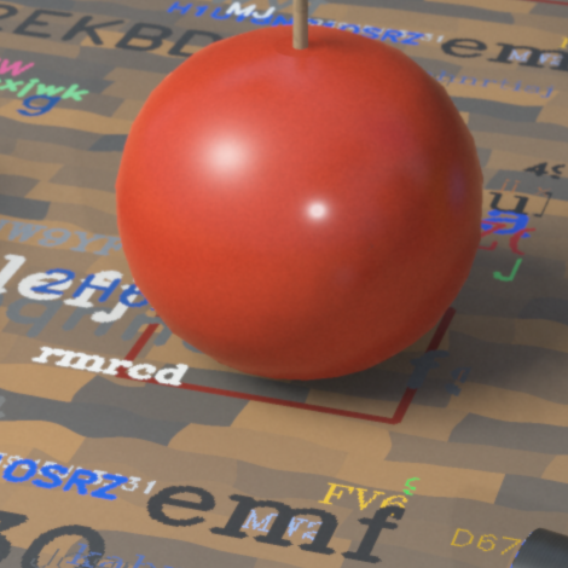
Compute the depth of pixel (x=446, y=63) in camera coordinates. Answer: Seen from the camera, pixel (x=446, y=63) lies at a depth of 49.1 cm.
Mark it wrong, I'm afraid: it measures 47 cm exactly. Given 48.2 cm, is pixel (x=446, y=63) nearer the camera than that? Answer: Yes.
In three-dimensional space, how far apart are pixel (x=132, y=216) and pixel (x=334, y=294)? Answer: As the crow flies, pixel (x=132, y=216) to pixel (x=334, y=294) is 3.5 cm.
